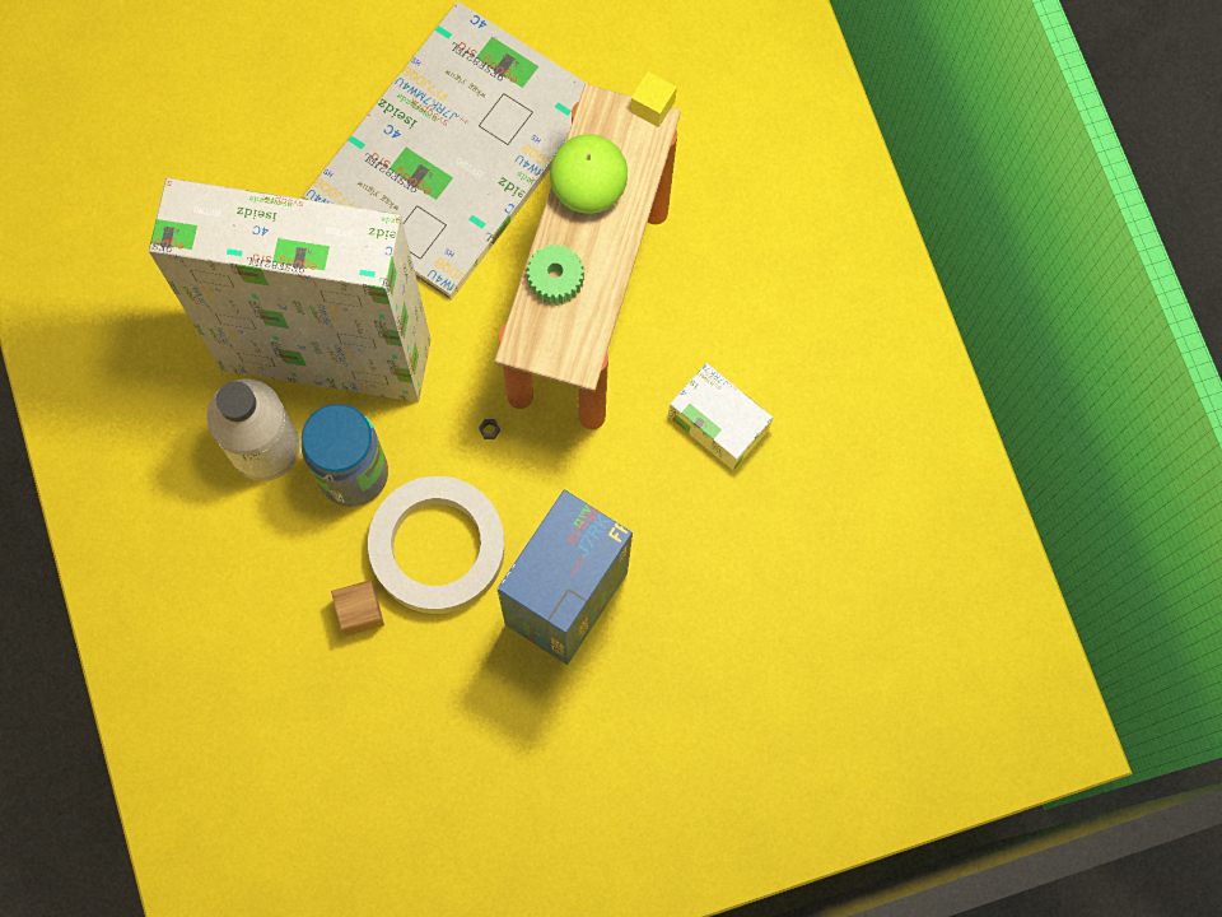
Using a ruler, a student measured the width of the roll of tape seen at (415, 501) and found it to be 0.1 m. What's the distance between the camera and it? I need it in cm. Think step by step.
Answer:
True size = 10.0 cm (your figure)
Endpoints: (368, 545), (504, 545)
Apparent size = 504 - 368 = 136 px
Focal length ~ 1840 px
Depth = focal length * true size / apparent size = 1840 * 10.0 / 136 = 135.3 cm
